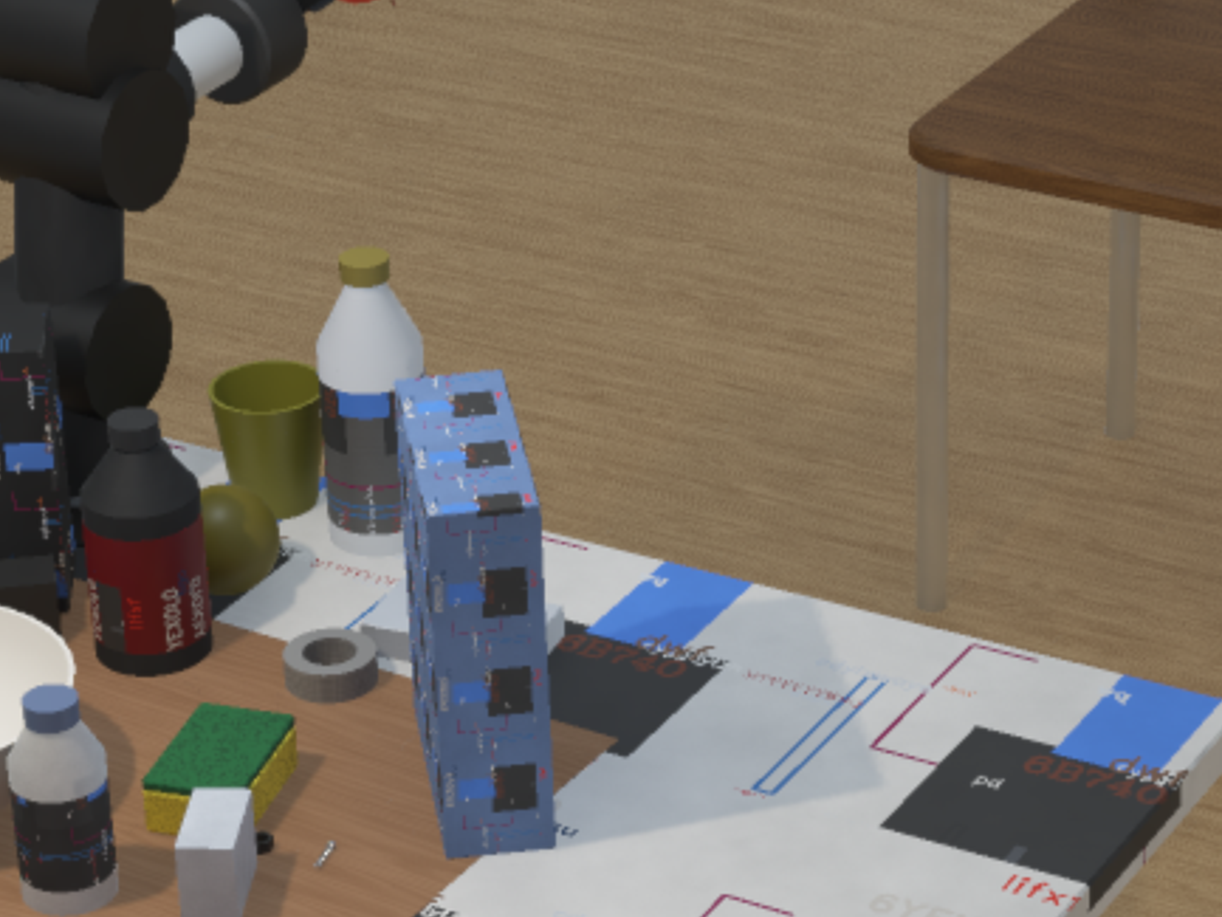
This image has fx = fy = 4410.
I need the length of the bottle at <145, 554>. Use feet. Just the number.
0.5
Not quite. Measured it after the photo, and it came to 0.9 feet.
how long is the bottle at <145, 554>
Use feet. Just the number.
0.9
